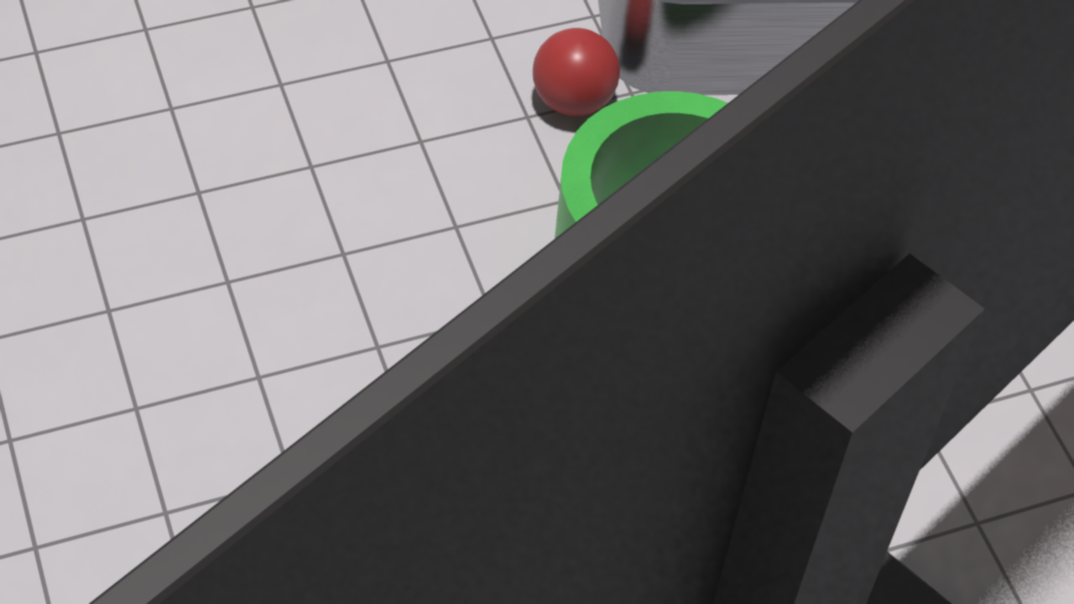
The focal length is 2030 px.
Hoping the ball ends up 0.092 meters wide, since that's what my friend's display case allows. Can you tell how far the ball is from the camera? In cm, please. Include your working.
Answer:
True span ≈ 3.9 cm
Edge pixels: (532, 71), (619, 71)
Span in pixels = 619 - 532 = 87 px
Depth = focal length · true span / span in pixels = 2030 · 3.9 / 87 = 91.0 cm
